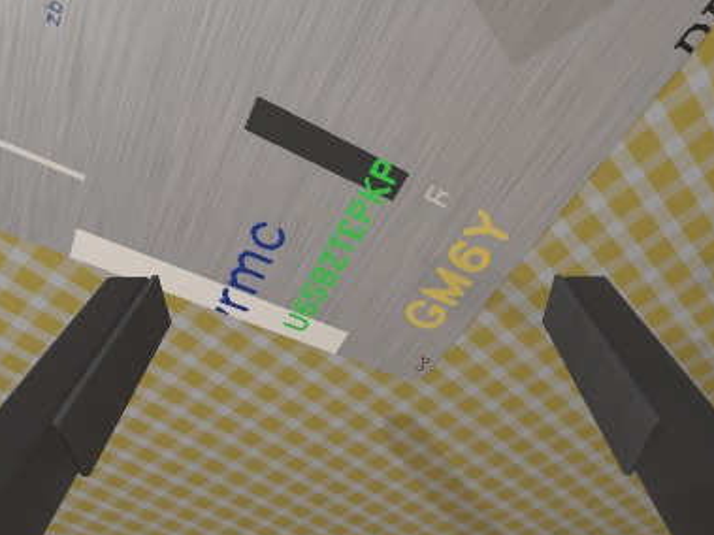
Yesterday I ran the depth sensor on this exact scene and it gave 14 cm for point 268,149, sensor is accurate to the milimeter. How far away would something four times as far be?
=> That comes to 56 cm.
